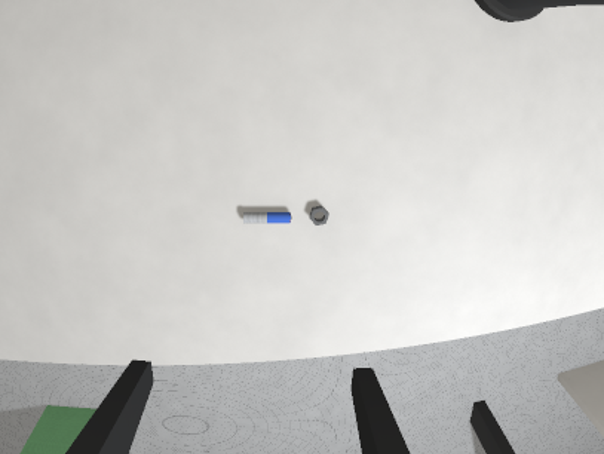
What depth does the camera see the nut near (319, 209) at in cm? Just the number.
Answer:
42
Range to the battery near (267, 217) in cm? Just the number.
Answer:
42
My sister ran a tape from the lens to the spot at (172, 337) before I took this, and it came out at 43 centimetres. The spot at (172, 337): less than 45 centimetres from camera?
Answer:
yes
